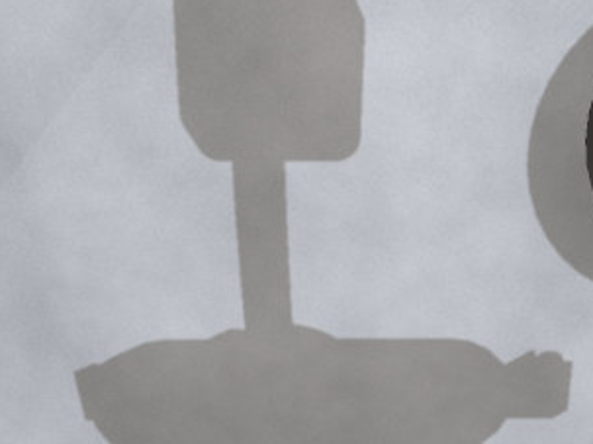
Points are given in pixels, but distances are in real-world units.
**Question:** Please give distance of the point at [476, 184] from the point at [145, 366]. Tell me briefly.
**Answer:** Approximately 12.7 cm.

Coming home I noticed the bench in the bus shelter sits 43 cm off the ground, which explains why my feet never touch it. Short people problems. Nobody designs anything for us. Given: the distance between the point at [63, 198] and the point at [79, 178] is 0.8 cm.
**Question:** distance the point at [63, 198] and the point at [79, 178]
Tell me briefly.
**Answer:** 0.8 cm, as you mentioned.

